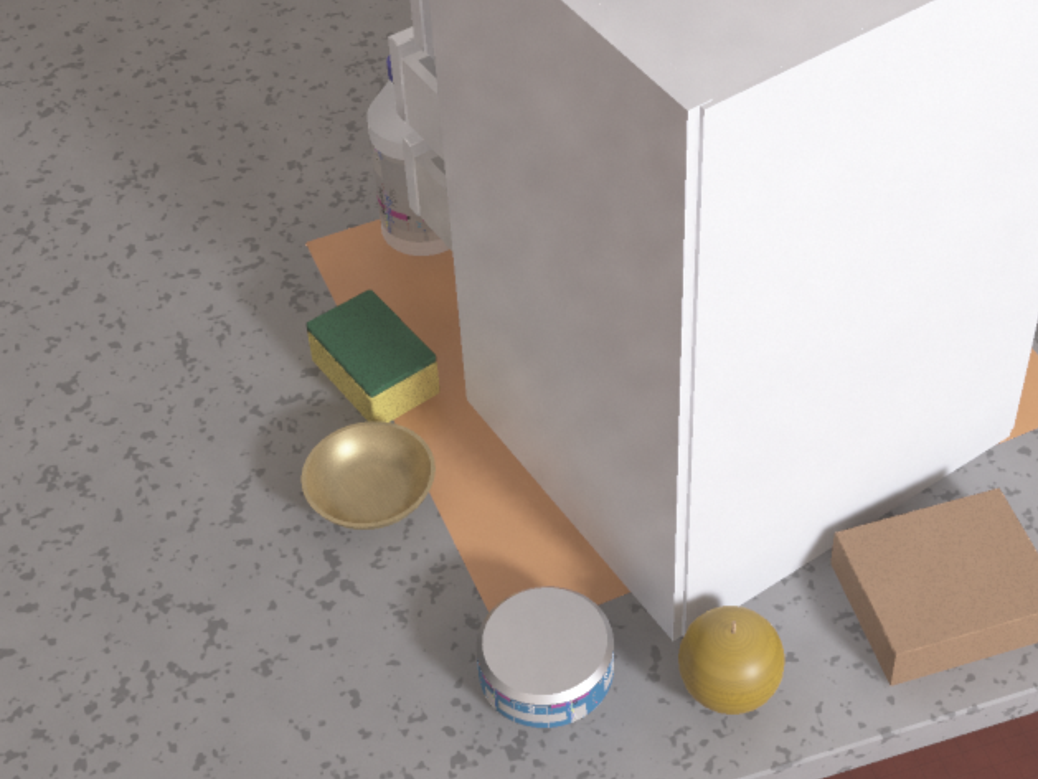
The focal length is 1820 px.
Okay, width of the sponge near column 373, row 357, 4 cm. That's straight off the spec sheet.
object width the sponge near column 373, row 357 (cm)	4
